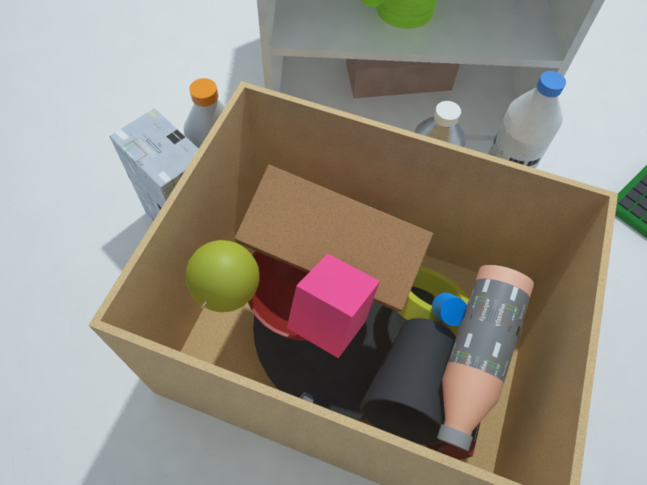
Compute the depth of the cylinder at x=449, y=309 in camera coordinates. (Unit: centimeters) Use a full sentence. The distance from the camera to the cylinder at x=449, y=309 is 56.8 centimeters.
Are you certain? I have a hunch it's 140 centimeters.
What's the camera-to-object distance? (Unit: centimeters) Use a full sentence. In camera coordinates, the cylinder at x=449, y=309 has a depth of 56.8 centimeters.
